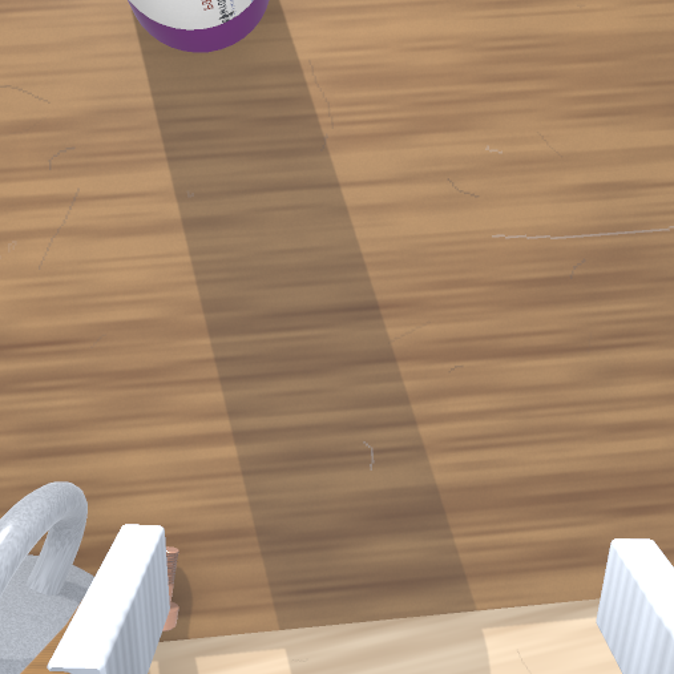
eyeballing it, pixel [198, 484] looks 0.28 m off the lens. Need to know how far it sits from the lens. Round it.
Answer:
It's 0.21 m away.
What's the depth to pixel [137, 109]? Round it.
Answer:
0.22 m.
